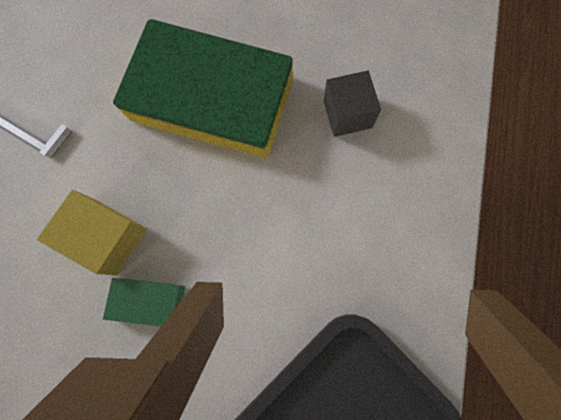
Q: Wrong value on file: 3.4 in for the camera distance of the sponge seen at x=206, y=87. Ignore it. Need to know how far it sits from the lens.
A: ~9.5 in
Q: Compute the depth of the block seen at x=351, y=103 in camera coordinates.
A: ~9.1 in
